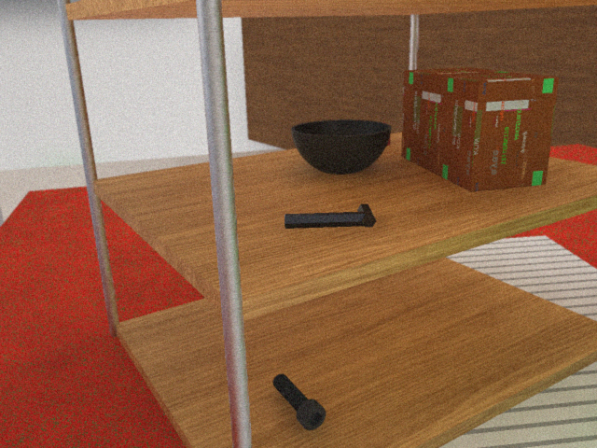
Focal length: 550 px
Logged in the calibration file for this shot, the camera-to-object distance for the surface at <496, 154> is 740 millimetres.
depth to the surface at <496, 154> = 740 millimetres
